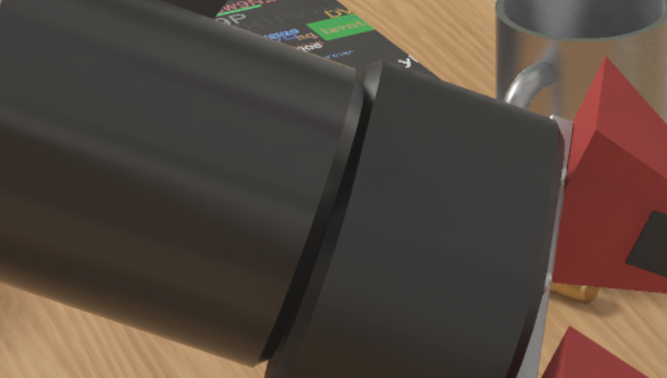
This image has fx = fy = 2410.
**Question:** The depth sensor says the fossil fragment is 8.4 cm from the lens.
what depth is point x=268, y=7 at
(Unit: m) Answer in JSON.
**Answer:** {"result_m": 1.097}

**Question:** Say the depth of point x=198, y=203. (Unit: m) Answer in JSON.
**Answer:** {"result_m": 0.479}

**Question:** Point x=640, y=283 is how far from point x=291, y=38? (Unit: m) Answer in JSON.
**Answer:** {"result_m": 0.527}

